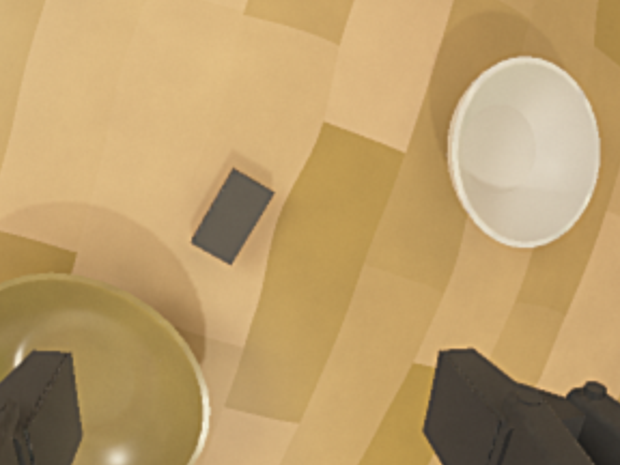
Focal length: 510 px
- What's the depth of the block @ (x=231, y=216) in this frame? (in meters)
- around 0.245 m
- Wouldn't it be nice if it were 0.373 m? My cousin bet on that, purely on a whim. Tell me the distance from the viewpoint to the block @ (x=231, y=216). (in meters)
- around 0.245 m
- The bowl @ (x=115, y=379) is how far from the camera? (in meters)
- around 0.259 m
